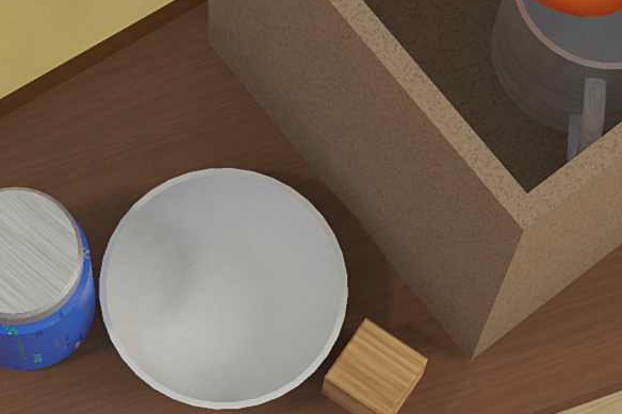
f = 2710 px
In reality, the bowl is 11.3 centimetres wide.
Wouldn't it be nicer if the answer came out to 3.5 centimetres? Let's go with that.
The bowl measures 11.3 centimetres across.
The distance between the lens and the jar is 118 centimetres.
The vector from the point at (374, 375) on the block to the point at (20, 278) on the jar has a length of 17.1 centimetres.
